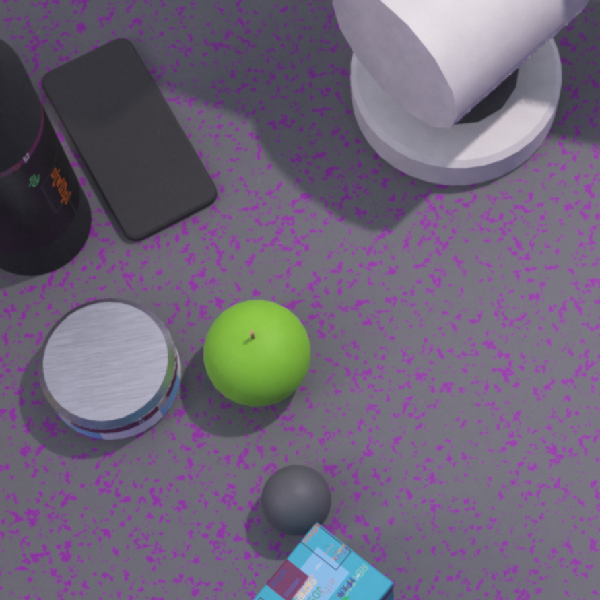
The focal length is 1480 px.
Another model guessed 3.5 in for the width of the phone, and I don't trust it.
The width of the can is 3.3 in.
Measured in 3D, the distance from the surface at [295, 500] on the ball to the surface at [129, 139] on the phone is 11.1 in.
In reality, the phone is 2.7 in wide.
